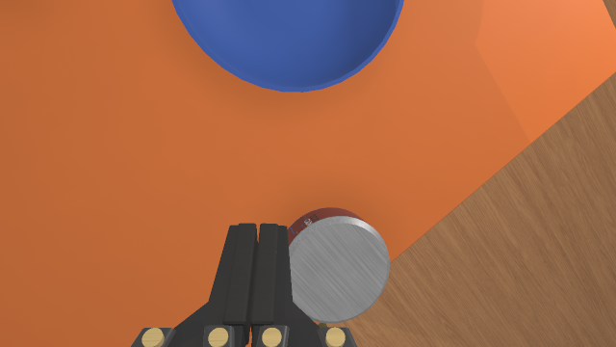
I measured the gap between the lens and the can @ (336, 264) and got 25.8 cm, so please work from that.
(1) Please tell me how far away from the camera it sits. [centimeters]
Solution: 25.8
